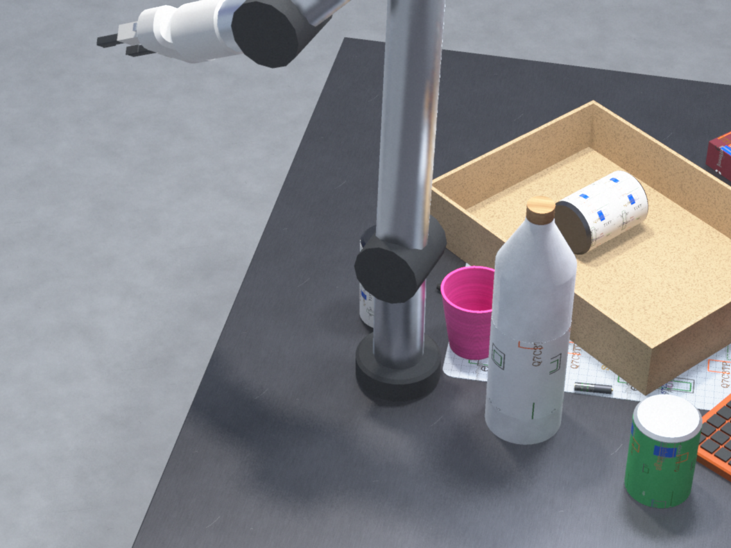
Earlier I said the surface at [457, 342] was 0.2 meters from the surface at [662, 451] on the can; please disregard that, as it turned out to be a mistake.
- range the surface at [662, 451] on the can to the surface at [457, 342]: 0.3 meters.
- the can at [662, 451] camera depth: 2 meters.
